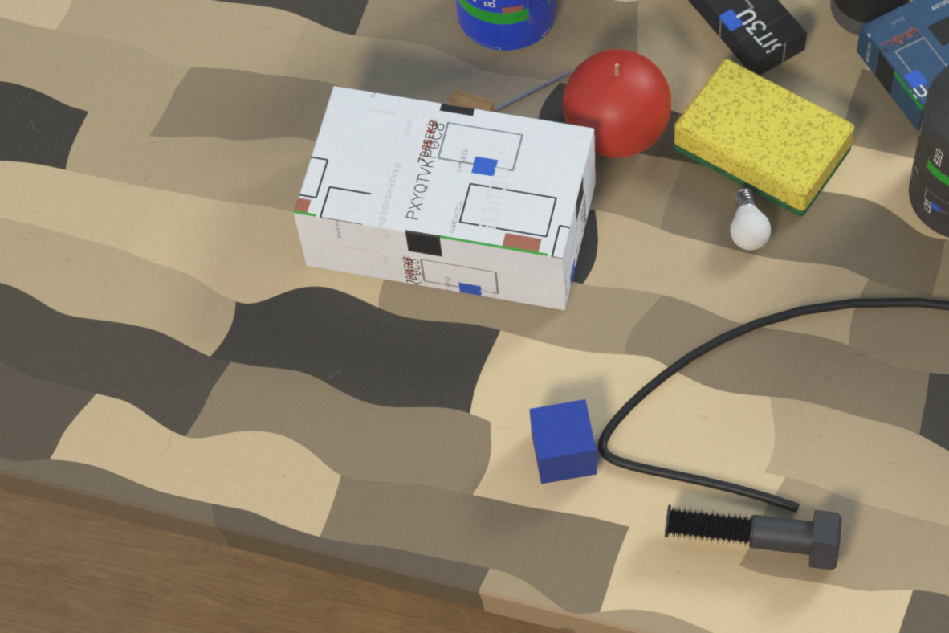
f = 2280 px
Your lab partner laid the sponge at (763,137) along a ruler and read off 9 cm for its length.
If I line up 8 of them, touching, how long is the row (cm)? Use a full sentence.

That would be 72 cm.

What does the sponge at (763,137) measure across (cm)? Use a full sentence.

The span of the sponge at (763,137) from edge to edge is 6 cm.

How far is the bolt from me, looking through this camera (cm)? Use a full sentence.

The depth of the bolt is 117 cm.

